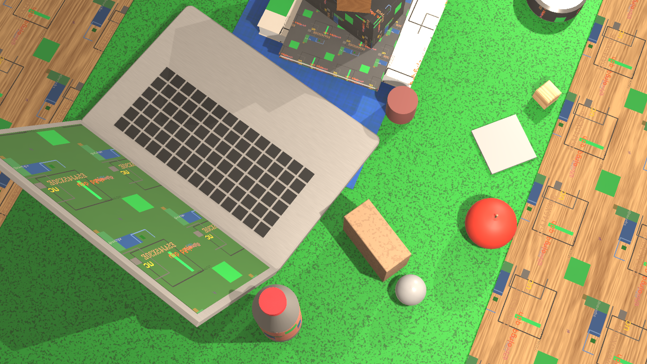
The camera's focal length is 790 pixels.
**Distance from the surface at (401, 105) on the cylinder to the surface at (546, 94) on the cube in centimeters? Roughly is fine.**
20 cm

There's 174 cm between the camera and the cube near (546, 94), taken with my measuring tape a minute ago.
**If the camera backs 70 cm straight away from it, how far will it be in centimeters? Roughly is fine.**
244 cm

